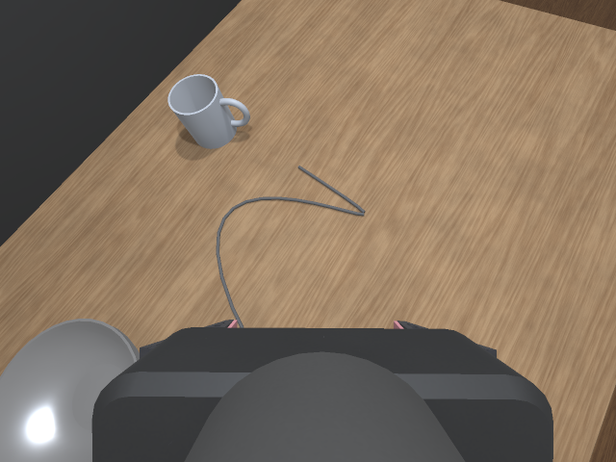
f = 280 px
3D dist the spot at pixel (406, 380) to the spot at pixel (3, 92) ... 610 mm.
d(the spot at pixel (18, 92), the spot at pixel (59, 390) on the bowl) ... 422 mm.
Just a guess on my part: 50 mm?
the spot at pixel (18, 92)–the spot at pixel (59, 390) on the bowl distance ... 422 mm.
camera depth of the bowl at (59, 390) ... 358 mm.
